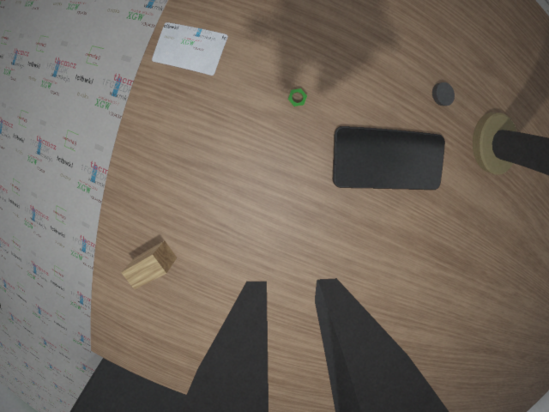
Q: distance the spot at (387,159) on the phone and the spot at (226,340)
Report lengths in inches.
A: 11.9
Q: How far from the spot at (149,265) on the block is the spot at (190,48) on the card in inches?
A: 10.9
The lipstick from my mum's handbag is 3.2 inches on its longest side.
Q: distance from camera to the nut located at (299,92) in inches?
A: 11.4
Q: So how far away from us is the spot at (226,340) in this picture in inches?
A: 2.7
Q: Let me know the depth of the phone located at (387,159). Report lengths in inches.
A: 12.4
